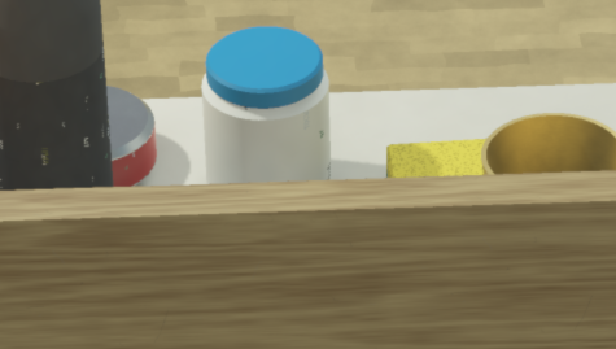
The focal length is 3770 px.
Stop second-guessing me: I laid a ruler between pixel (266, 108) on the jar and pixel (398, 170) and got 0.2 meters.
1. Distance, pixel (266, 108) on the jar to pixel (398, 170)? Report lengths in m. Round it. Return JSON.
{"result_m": 0.2}
